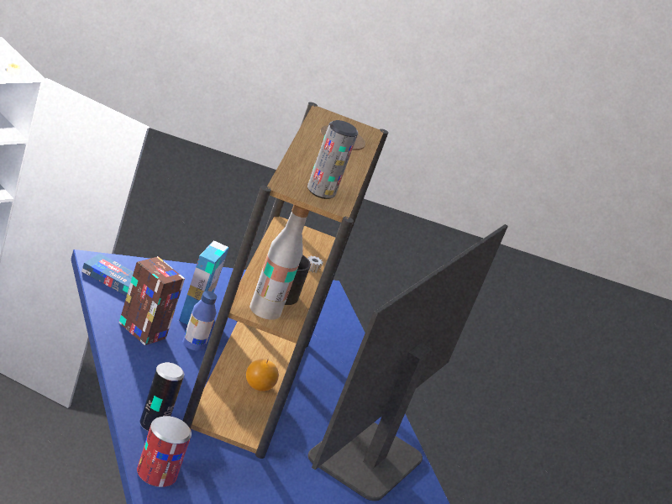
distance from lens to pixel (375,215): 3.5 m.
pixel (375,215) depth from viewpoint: 3.5 m
